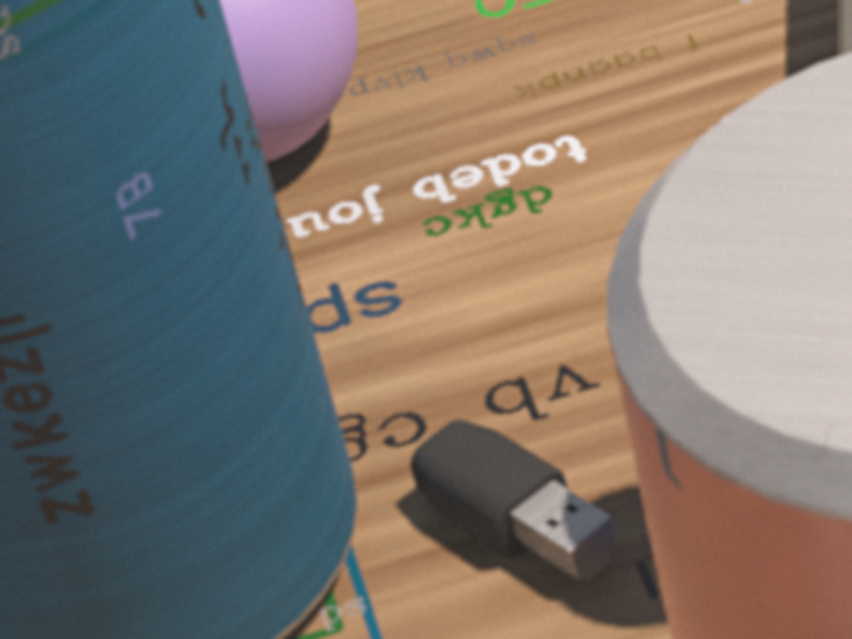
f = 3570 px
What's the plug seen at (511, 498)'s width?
Approximately 1.4cm.
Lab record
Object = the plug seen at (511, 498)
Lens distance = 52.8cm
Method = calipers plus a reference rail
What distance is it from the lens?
52.8cm.
